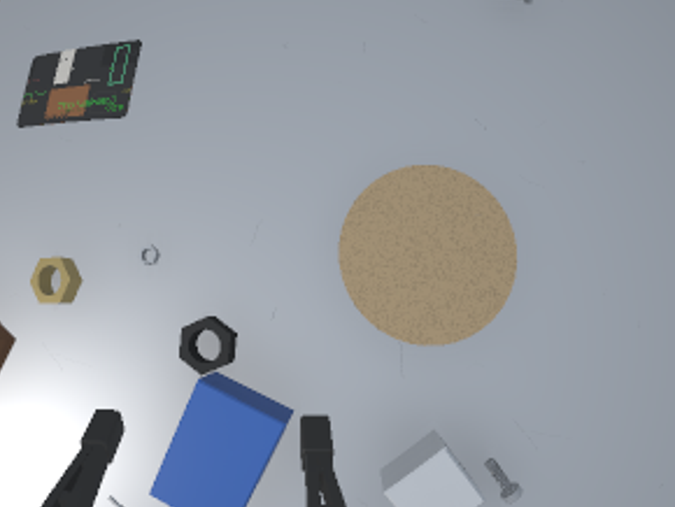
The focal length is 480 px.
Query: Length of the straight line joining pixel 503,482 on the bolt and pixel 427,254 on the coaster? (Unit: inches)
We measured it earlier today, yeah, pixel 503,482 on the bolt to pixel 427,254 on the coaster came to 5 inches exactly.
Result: 5 inches
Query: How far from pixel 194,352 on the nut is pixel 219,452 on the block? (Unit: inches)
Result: ~2 inches
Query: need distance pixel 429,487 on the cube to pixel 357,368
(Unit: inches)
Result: ~3 inches
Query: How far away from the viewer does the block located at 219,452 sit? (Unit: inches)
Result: ~8 inches
